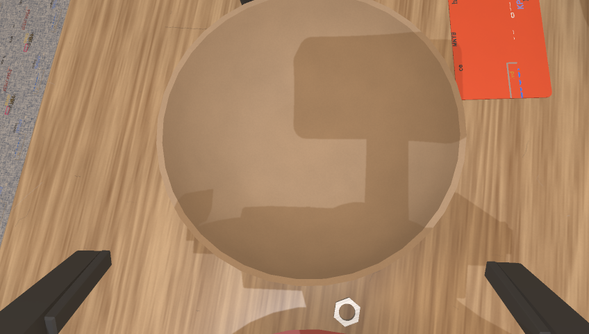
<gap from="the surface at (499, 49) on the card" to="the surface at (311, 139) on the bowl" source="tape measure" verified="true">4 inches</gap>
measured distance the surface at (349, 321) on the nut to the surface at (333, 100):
4 inches.
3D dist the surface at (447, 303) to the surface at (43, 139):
8 inches.
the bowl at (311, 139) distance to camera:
8 inches.
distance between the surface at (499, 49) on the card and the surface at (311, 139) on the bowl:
4 inches.
